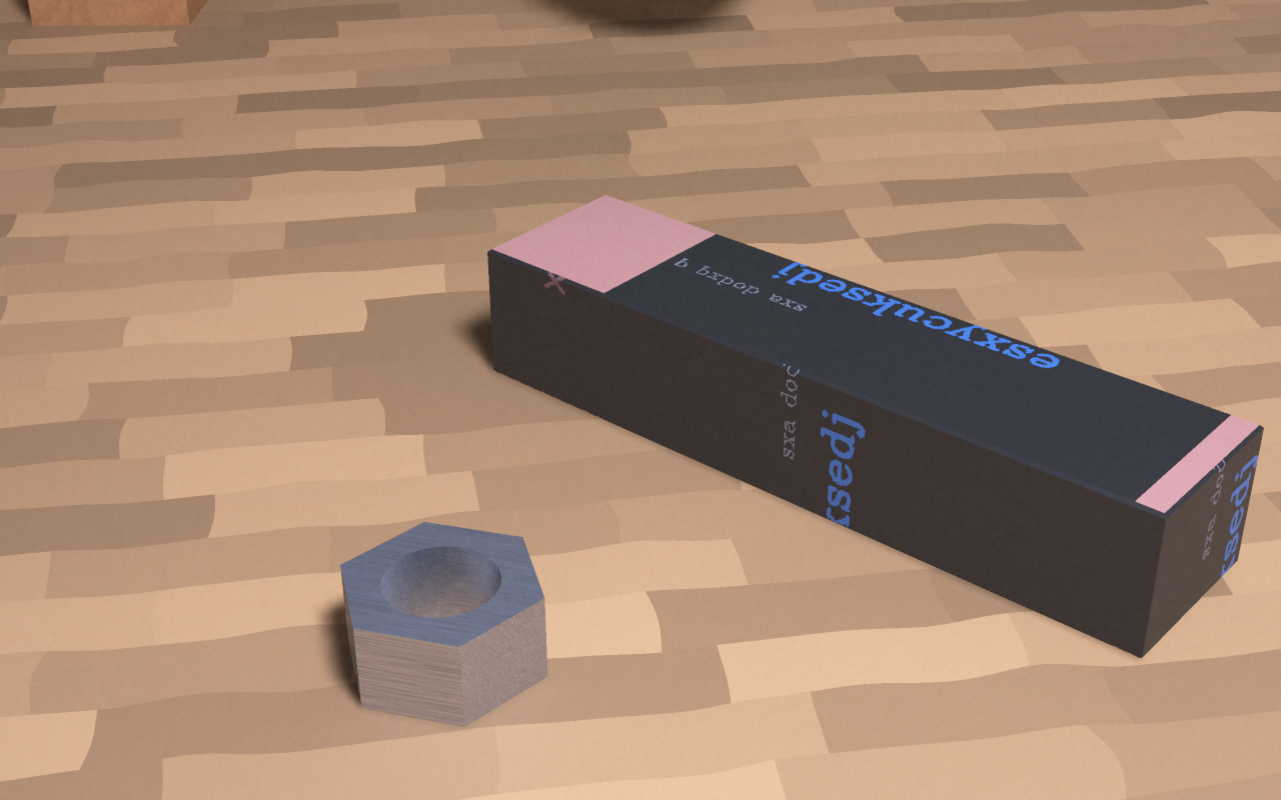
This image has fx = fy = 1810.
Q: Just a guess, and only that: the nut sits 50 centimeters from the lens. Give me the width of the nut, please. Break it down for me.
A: Depth: about 36.0 cm
Opposite edges: (348, 634), (544, 613)
Size in pixels = sqrt((544 - 348)^2 + (634 - 613)^2) = 197 px
Physical size = depth * size in pixels / focal length = 36.0 * 197 / 1810 = 3.9 cm
